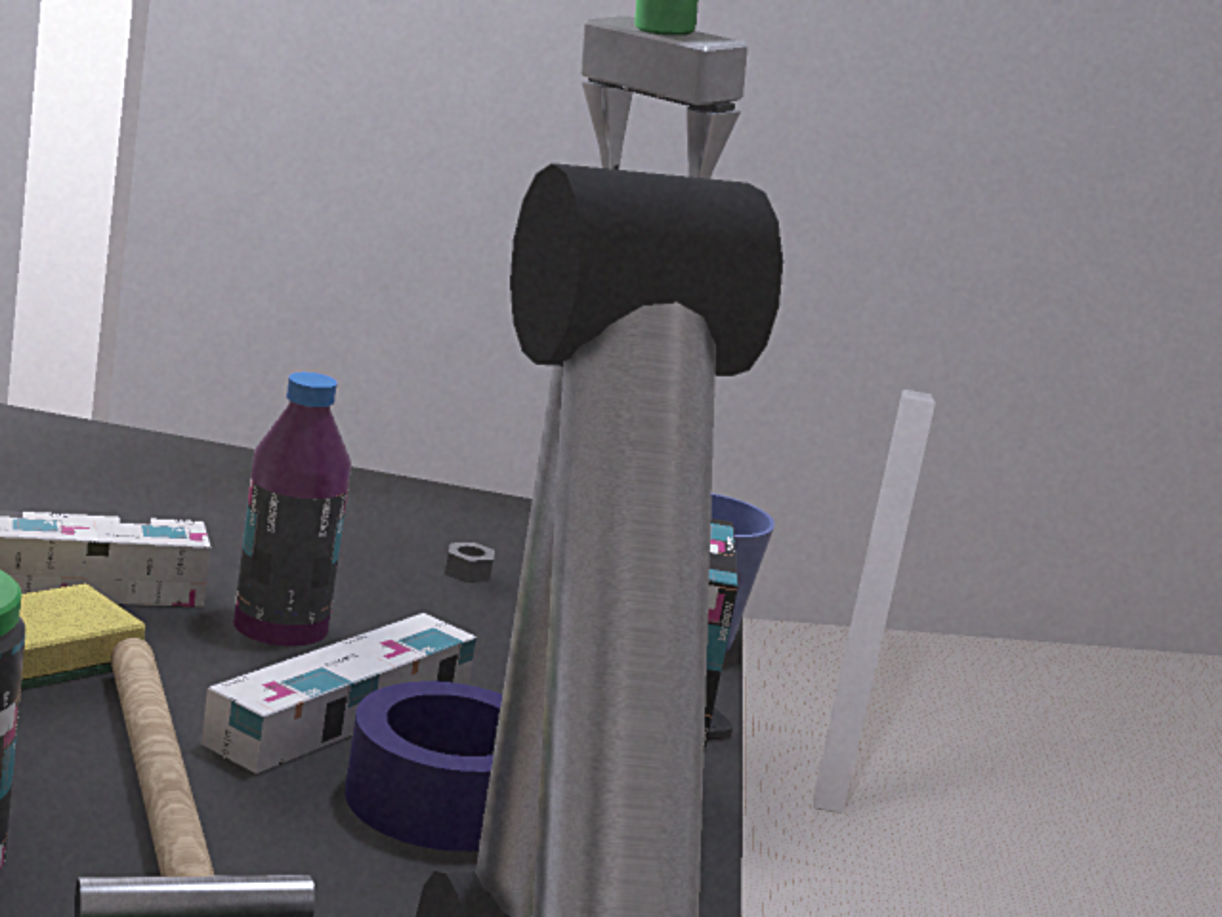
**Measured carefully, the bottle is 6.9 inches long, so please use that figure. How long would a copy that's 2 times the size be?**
13.8 inches.

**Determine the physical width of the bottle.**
Approx. 2.3 inches.

